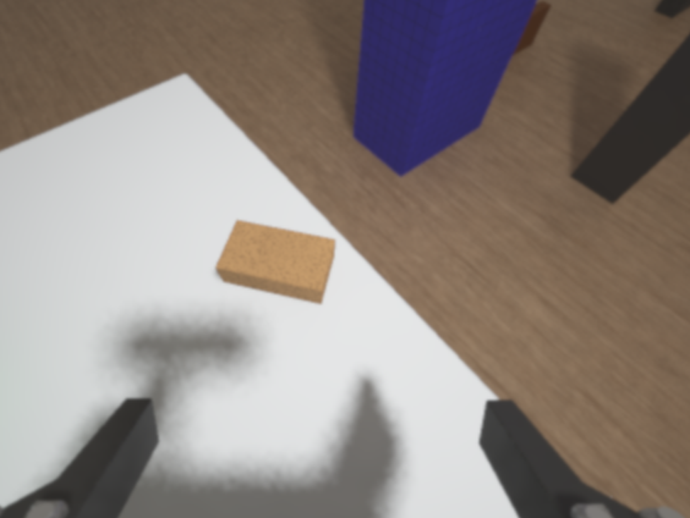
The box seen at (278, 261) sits 0.222 meters from the camera.
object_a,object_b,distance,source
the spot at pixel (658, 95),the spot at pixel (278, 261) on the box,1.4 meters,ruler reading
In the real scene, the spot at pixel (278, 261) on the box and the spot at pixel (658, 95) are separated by 1.4 meters, point to point.
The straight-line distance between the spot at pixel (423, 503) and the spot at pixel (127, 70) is 2.205 meters.
